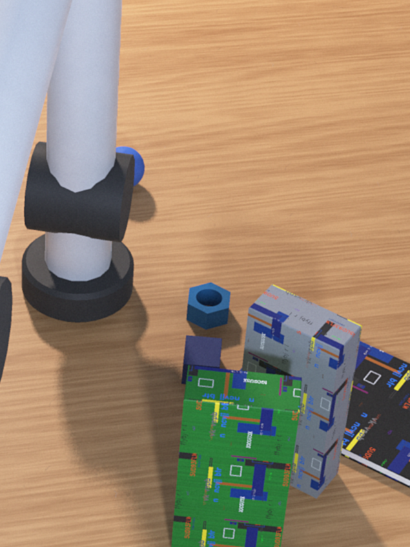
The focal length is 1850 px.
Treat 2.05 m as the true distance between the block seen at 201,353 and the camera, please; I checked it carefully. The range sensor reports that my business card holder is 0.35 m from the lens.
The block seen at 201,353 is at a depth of 2.05 m.
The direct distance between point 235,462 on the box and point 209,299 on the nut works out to 0.4 m.
